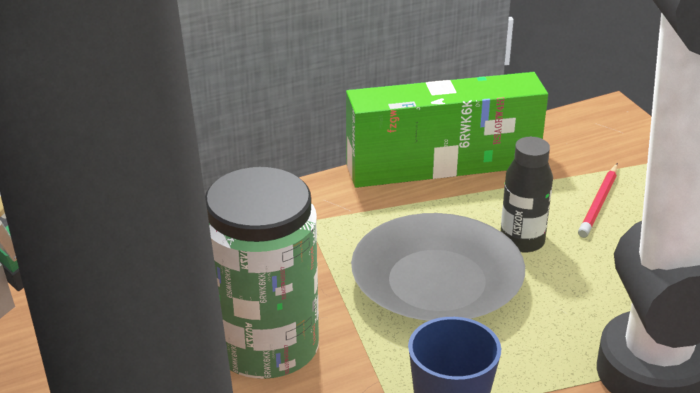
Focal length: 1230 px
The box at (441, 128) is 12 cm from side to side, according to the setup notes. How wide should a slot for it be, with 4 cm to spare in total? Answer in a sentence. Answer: It works out to 16 cm.
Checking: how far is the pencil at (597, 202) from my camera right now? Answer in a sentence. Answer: That's 148.5 cm.
